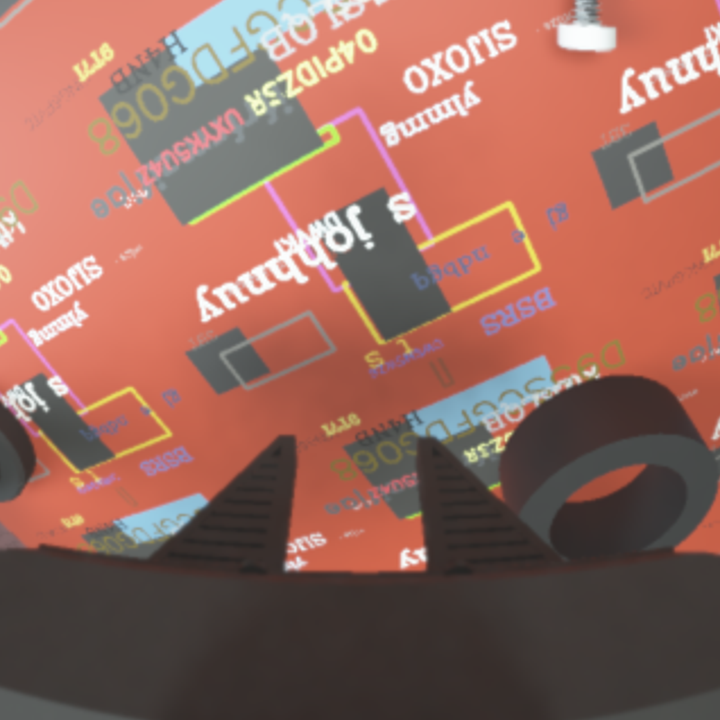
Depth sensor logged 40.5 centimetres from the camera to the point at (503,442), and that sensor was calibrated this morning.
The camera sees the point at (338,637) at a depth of 10.4 centimetres.
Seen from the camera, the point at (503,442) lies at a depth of 40.5 centimetres.
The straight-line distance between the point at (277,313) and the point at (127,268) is 9.5 centimetres.
